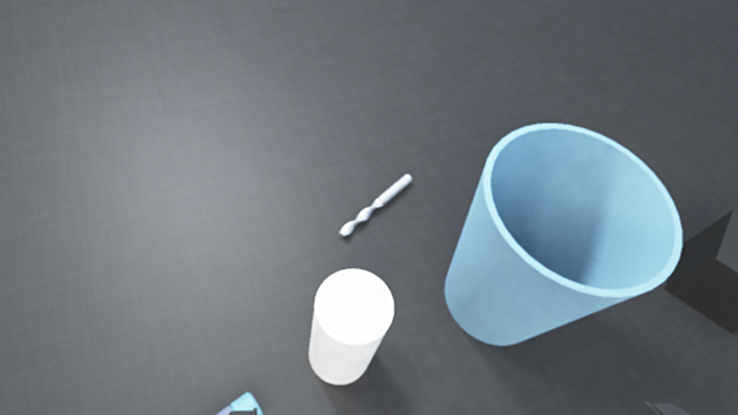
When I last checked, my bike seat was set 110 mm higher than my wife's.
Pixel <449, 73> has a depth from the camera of 396 mm.
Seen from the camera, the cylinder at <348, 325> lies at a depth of 198 mm.
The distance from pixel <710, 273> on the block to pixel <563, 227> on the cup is 99 mm.
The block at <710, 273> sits 284 mm from the camera.
